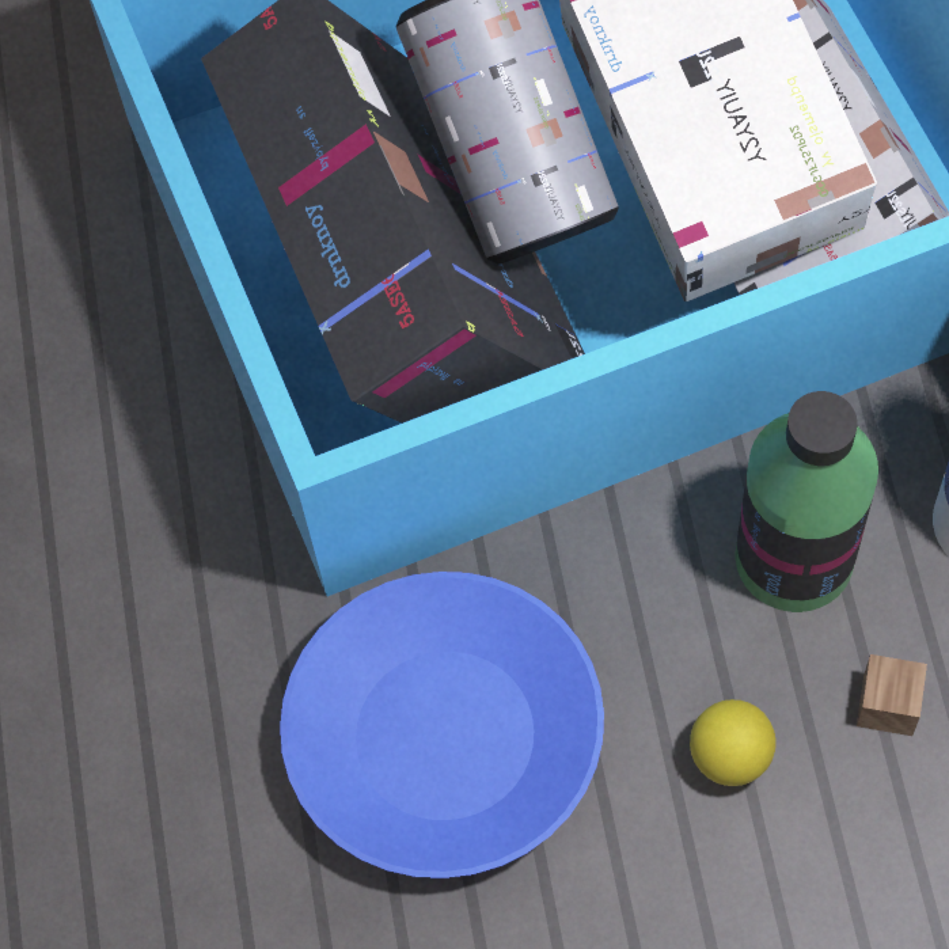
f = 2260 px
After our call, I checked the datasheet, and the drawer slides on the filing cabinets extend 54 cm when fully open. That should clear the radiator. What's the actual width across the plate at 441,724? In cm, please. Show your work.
Distance from the camera ~ 104.2 cm
Edge pixels: (297, 797), (585, 653)
Apparent size = sqrt((585 - 297)**2 + (797 - 653)**2) = 322 px
True size = distance from the camera * apparent size / focal length = 104.2 * 322 / 2260 = 14.8 cm
